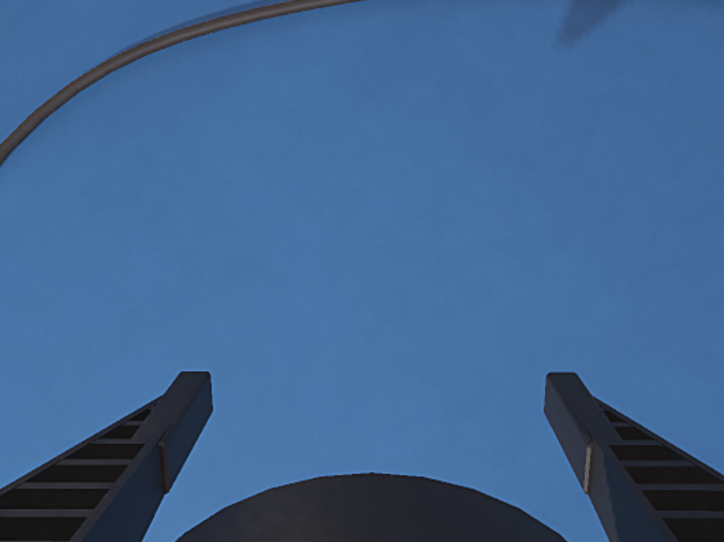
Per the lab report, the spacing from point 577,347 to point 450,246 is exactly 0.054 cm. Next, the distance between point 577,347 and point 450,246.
I think there's been a mix-up: it looks like 0.054 m, not 0.054 cm.

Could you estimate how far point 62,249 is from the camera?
Approximately 0.26 m.

